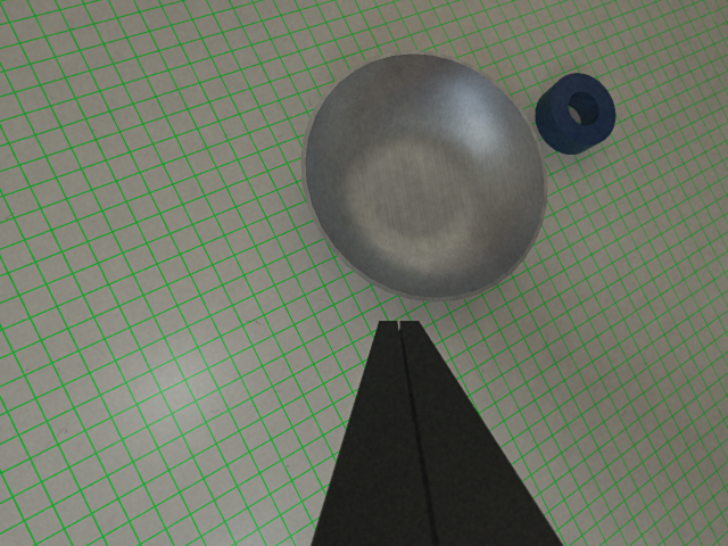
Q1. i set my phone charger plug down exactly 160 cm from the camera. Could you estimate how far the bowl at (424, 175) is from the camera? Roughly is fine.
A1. Roughly 26 cm from the viewpoint.

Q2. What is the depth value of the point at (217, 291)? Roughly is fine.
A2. Depth: 23 cm.

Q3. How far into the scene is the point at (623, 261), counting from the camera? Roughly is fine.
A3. Around 29 cm.

